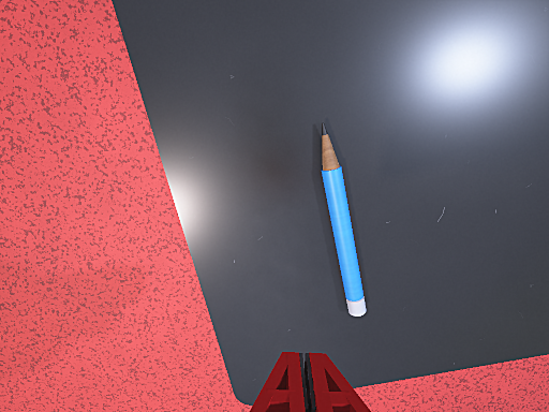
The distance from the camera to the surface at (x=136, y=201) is 8 inches.
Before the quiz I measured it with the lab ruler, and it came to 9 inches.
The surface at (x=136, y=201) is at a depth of 9 inches.
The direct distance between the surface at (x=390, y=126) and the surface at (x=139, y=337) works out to 10 inches.
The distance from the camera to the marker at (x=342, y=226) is 9 inches.
